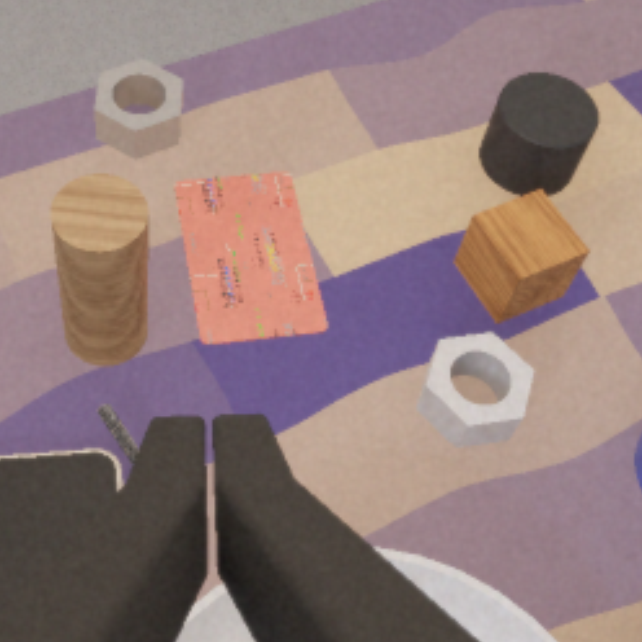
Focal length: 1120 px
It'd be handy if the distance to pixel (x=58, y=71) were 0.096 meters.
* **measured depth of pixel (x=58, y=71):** 1.353 meters.
